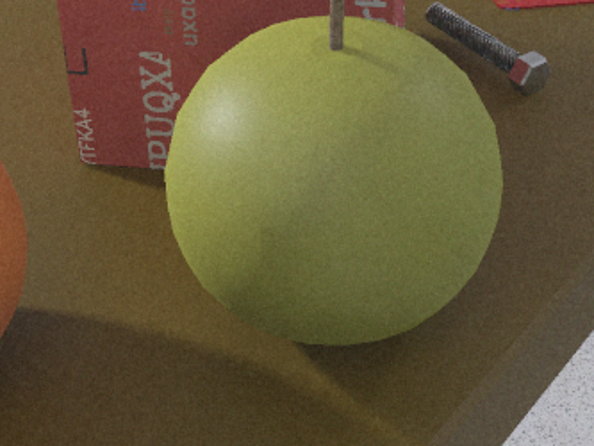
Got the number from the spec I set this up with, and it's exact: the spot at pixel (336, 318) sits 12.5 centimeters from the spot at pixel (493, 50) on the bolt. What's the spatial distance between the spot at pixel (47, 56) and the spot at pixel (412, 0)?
The distance from the spot at pixel (47, 56) to the spot at pixel (412, 0) is 10.1 centimeters.

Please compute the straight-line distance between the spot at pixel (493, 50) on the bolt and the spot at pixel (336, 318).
The spot at pixel (493, 50) on the bolt and the spot at pixel (336, 318) are 12.5 centimeters apart.

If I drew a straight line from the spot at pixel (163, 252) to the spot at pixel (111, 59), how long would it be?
The vector from the spot at pixel (163, 252) to the spot at pixel (111, 59) has a length of 4.3 centimeters.

